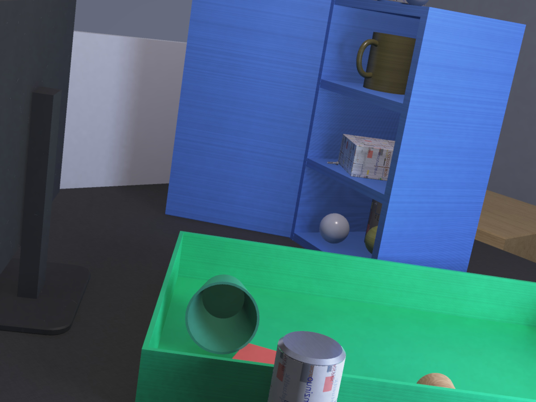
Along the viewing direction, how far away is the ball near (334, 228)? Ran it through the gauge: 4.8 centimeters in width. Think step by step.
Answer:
Real span = 4.8 cm (as stated)
Opposite edges: (319, 228), (349, 228)
Span in the image = 349 - 319 = 30 px
Focal length ≈ 740 px
Depth = focal length × real span / span in the image = 740 × 4.8 / 30 = 118.4 cm
